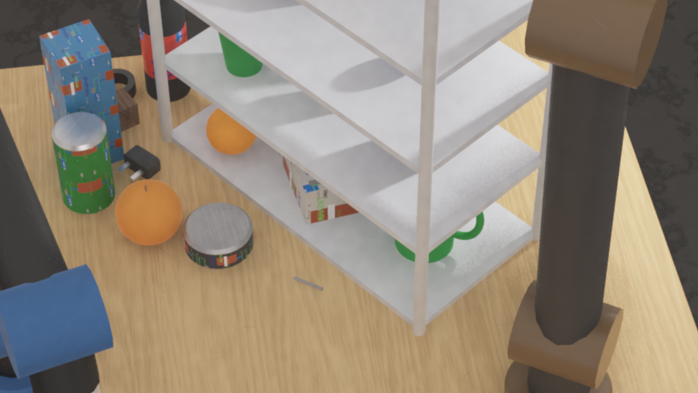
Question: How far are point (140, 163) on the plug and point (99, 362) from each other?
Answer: 1 ft.

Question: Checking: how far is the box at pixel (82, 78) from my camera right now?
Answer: 7.3 ft.

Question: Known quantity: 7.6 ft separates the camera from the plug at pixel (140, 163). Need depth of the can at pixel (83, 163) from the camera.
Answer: 7.3 ft.

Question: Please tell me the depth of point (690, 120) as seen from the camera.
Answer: 12.1 ft.

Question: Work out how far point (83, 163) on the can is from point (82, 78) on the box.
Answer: 0.3 ft.

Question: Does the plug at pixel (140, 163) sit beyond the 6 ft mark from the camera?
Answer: Yes.

